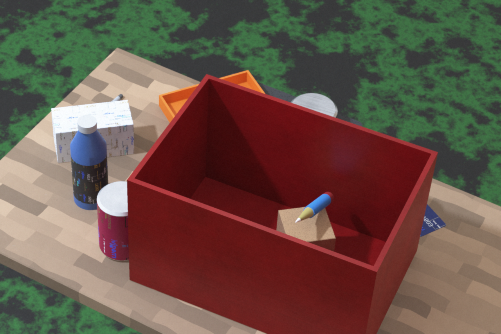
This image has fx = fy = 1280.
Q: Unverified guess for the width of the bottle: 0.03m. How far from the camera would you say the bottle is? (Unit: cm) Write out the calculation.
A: Physical size ≈ 5.6 cm
Endpoints: (71, 163), (106, 161)
Size in pixels = √((106 − 71)² + (163 − 161)²) = 35 px
Distance = focal length × physical size ÷ size in pixels = 1280 × 5.6 ÷ 35 = 204.8 cm
